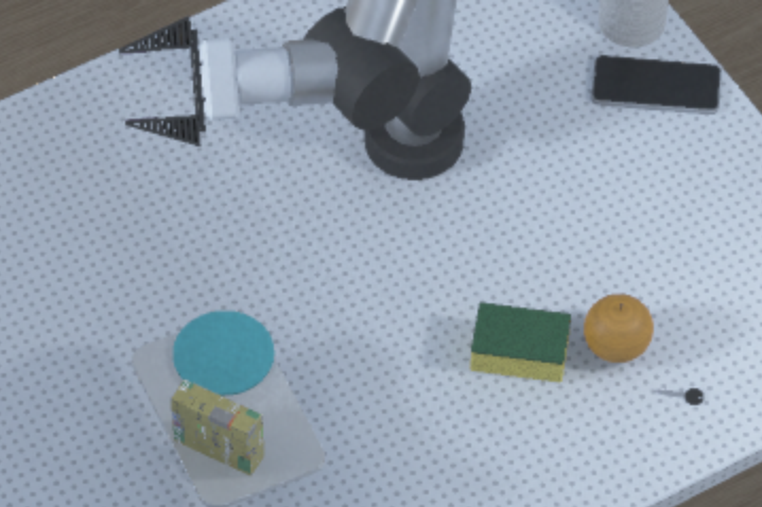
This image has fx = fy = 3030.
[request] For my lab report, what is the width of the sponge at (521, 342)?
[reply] roughly 0.09 metres
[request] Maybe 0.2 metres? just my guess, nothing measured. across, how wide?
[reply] Around 0.09 metres, I'd say.
